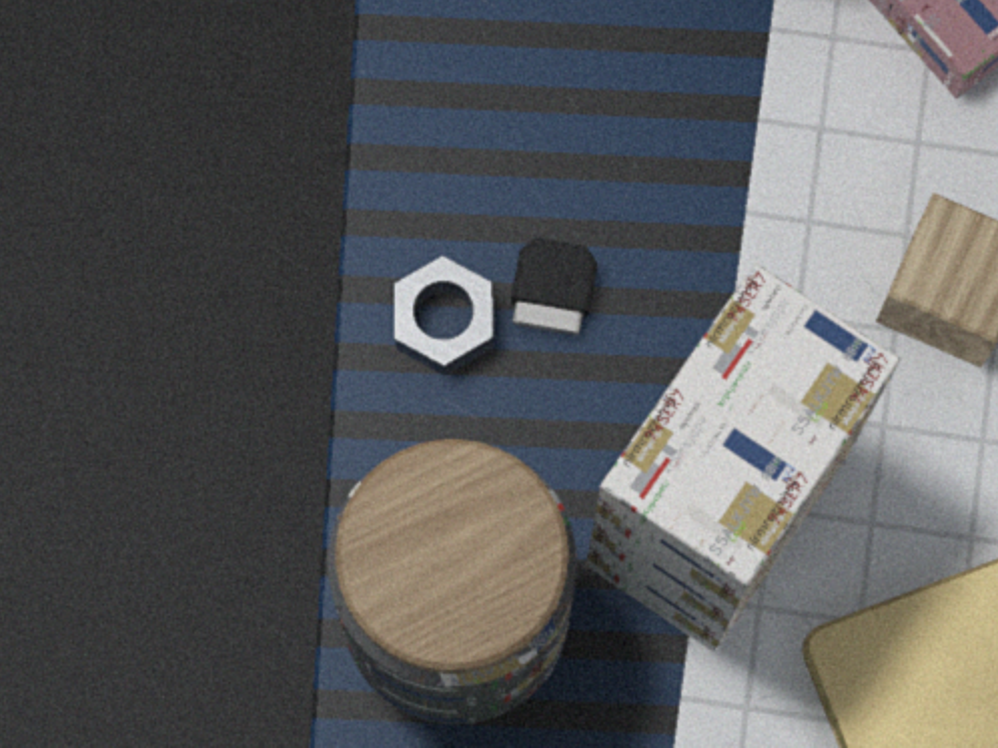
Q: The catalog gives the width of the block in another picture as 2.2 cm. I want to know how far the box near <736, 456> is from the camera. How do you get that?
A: True size: about 6.3 cm
Edge pixels: (657, 404), (810, 507)
Size in pixels = sqrt((810 - 657)^2 + (507 - 404)^2) = 184 px
Focal length: about 3210 px
Distance = focal length * true size / size in pixels = 3210 * 6.3 / 184 = 109.9 cm
